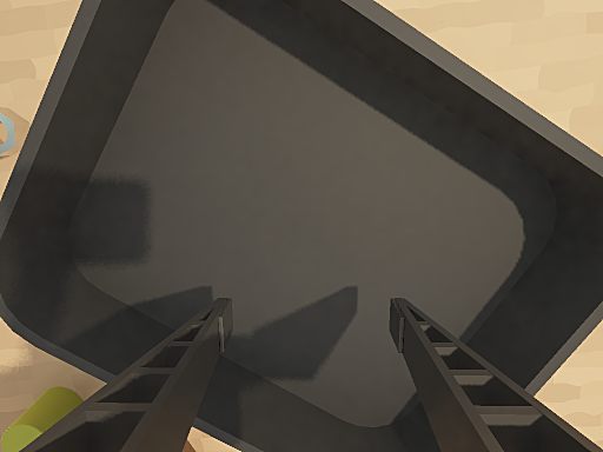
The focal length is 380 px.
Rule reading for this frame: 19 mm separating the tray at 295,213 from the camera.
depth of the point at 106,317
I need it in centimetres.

Around 18.5 centimeters.

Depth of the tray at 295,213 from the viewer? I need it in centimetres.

It looks closer to 18.7 centimeters, so I'd double-check that 19 mm.

